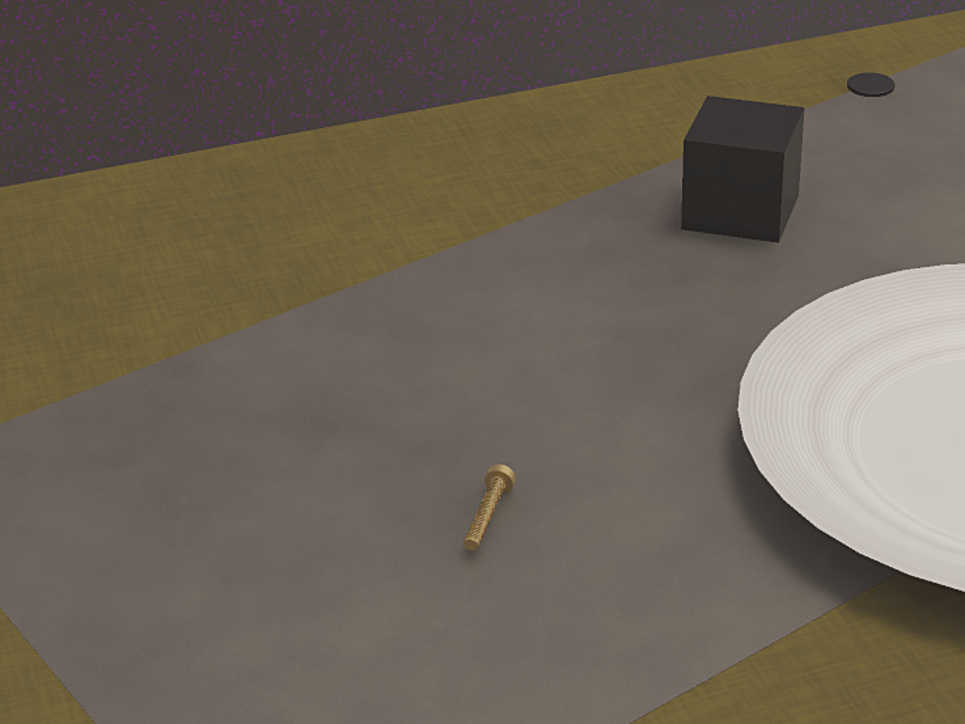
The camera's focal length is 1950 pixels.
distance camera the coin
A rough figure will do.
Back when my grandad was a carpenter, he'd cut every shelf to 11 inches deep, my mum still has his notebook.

approx. 34 inches

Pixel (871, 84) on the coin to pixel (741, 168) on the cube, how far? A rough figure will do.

approx. 6 inches

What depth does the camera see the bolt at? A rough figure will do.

approx. 24 inches

